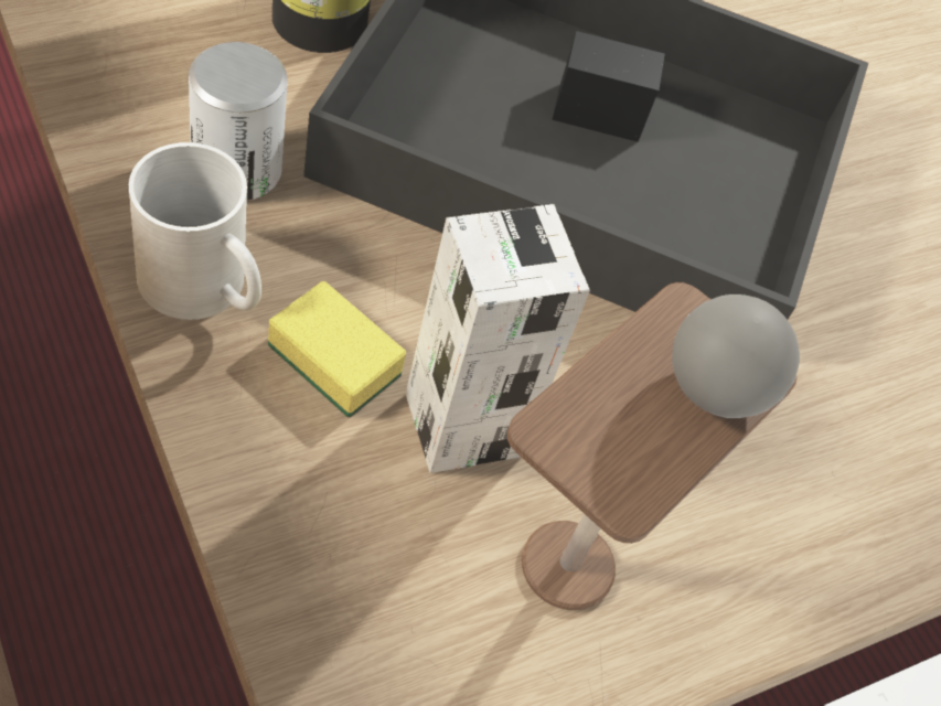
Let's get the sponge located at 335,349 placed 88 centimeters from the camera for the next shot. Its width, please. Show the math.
Depth ≈ 93.4 cm
Edges: (306, 380), (364, 315)
Apparent size = sqrt((364 - 306)^2 + (380 - 315)^2) = 87 px
Focal length ≈ 1270 px
Real size = depth * apparent size / focal length = 93.4 * 87 / 1270 = 6.4 cm
